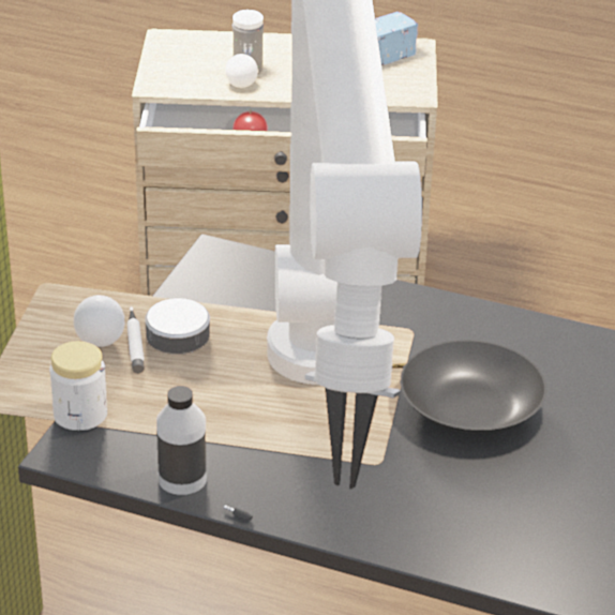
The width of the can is 0.08 m.
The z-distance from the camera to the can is 2.36 m.
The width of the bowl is 0.18 m.
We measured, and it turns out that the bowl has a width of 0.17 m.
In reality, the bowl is 0.17 m wide.
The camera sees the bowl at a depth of 2.17 m.
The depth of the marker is 2.21 m.
